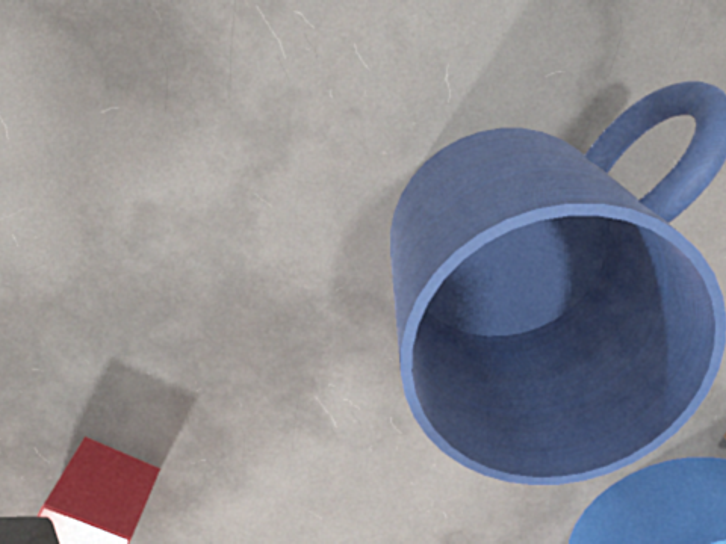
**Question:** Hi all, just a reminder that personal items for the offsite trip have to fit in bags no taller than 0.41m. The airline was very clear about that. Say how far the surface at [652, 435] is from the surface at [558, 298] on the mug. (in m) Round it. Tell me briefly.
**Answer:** Roughly 0.08m in a straight line.

